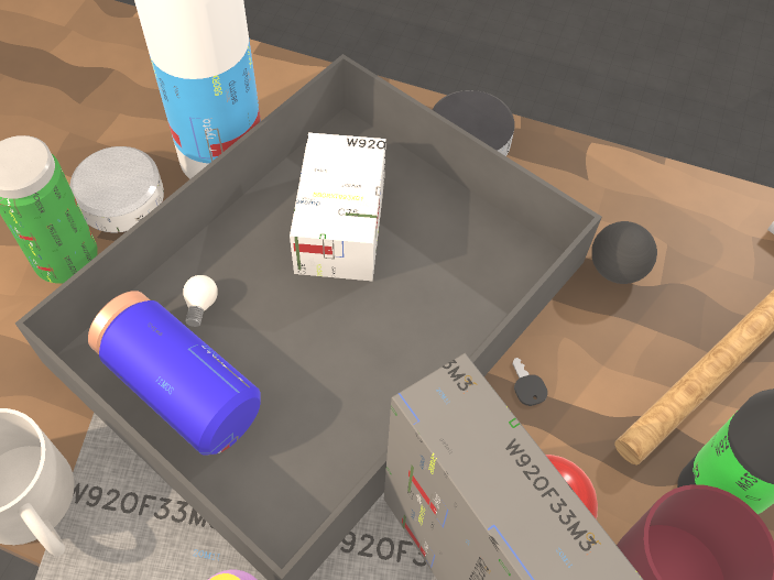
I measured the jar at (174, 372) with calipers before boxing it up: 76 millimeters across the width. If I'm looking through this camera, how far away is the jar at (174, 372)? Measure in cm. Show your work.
True size = 7.6 cm, as given
Endpoints: (145, 401), (200, 340)
Size in the image = sqrt((200 - 145)^2 + (401 - 340)^2) = 82 px
Focal length: about 870 px
Depth = focal length * true size / size in the image = 870 * 7.6 / 82 = 80.6 cm
